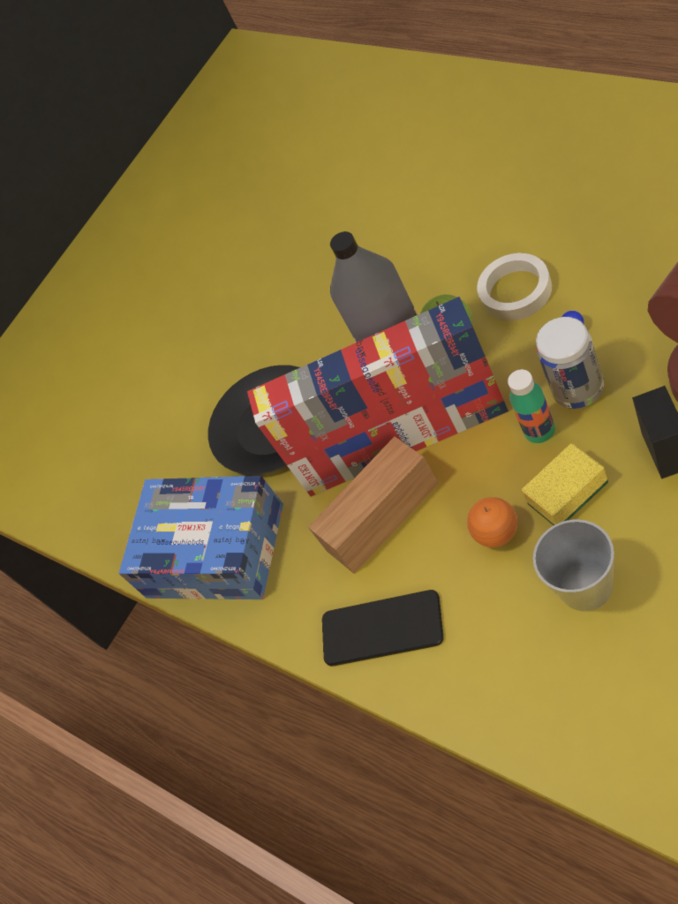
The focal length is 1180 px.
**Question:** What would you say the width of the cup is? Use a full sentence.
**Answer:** The width across the cup works out to 0.1 metres.

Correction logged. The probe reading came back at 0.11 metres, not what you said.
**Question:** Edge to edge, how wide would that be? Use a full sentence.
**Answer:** The width across the cup works out to 0.11 metres.

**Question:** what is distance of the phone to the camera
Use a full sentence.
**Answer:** The phone has a depth from the camera of 1.67 metres.

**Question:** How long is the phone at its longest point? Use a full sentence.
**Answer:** Along its longest axis, the phone measures 0.17 metres.

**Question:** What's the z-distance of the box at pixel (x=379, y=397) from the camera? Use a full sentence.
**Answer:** The box at pixel (x=379, y=397) has a depth from the camera of 1.7 metres.

